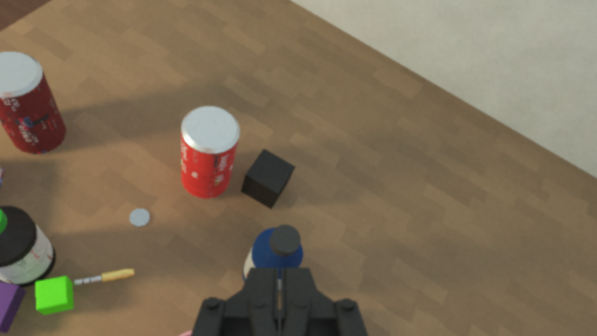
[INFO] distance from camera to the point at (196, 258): 19.8 inches
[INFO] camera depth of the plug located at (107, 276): 18 inches
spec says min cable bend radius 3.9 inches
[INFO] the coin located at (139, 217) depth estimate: 20.1 inches
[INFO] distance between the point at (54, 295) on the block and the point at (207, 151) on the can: 8.7 inches
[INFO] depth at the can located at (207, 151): 17.6 inches
